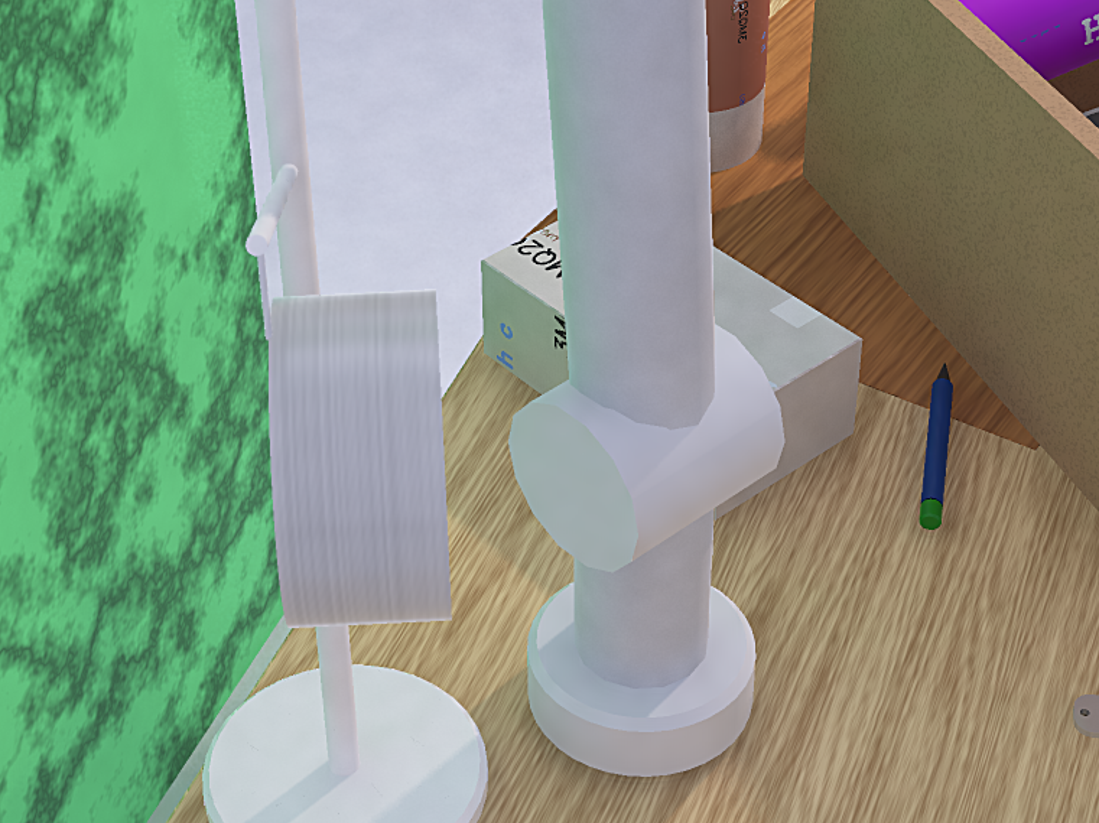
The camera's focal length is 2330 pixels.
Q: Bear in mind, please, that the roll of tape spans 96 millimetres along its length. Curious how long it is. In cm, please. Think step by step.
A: Real span ≈ 9.6 cm (as stated)
Answer: 9.6 cm
